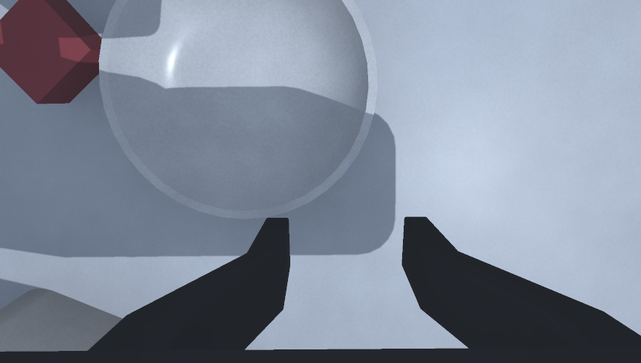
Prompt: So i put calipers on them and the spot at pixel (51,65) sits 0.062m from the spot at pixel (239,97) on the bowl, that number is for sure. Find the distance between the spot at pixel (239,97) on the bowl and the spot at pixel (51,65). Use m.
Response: 0.062m

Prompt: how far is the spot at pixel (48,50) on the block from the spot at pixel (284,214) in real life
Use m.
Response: 0.1m

